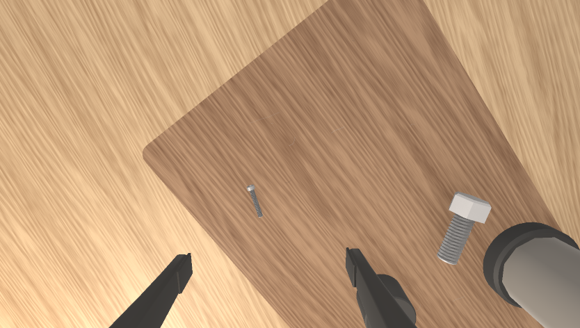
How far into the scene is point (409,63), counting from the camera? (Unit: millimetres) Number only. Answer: 280
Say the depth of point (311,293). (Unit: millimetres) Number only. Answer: 330
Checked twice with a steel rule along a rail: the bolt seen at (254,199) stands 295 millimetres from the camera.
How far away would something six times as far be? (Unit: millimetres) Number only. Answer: 1770
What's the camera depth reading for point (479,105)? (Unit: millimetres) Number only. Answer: 283
